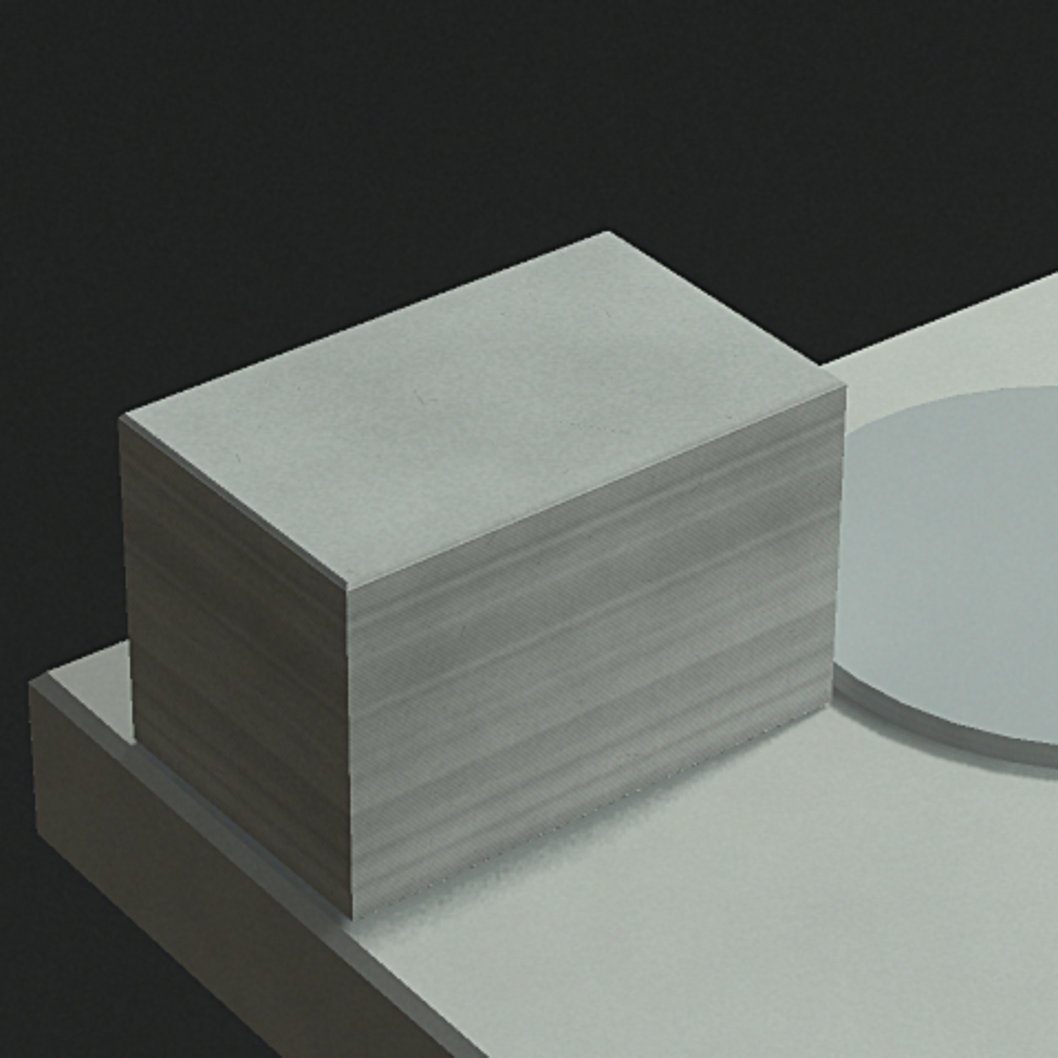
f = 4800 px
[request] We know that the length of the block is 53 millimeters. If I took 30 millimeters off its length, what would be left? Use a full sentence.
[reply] That comes to 23 millimeters.
